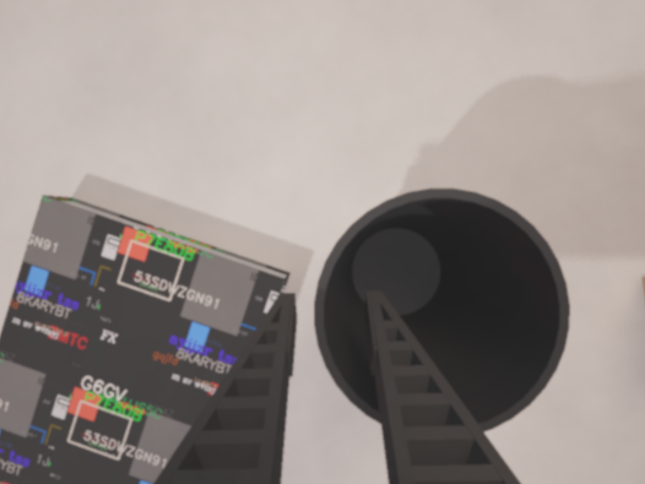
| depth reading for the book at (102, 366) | 19.8 cm |
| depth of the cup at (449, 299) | 18.6 cm |
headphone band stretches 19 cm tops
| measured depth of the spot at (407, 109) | 20.3 cm |
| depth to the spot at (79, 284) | 19.6 cm |
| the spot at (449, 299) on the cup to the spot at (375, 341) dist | 9.1 cm |
